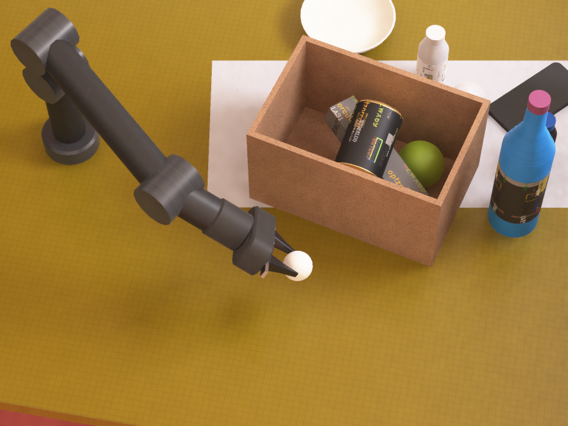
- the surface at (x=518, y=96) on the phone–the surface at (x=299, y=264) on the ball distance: 1.7 feet
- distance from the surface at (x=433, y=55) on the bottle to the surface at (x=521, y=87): 0.6 feet
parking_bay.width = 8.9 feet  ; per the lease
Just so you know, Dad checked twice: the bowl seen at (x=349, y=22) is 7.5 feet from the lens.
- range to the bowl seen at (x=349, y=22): 7.5 feet
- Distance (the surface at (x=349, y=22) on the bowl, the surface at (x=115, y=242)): 1.7 feet
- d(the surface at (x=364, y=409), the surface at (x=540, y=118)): 1.4 feet
